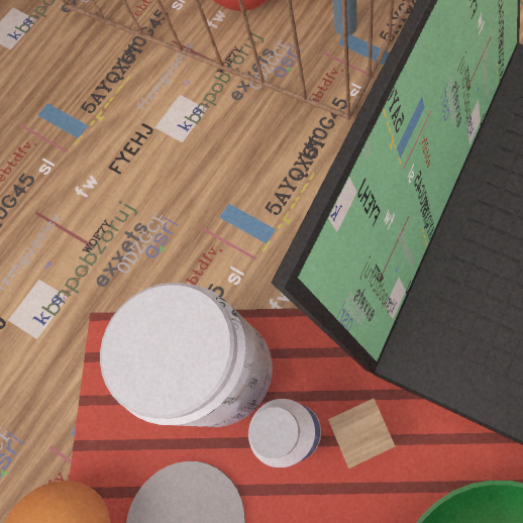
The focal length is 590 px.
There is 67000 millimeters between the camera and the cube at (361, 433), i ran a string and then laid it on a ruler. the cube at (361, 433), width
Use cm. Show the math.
67000 millimeters can't be right, so I'll go by the picture.
Distance ≈ 43.2 cm
Opposite edges: (338, 443), (383, 423)
Span in pixels = √((383 - 338)² + (443 - 423)²) = 49 px
True span = distance × span in pixels / focal length = 43.2 × 49 / 590 = 3.6 cm
